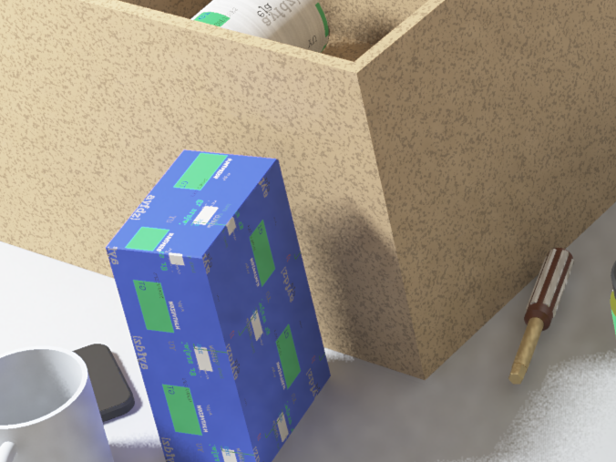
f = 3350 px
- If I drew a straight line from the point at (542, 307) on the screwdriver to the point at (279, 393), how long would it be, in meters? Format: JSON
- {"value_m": 0.17}
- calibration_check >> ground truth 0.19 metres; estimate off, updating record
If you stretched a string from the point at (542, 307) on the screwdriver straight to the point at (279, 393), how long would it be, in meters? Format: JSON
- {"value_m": 0.19}
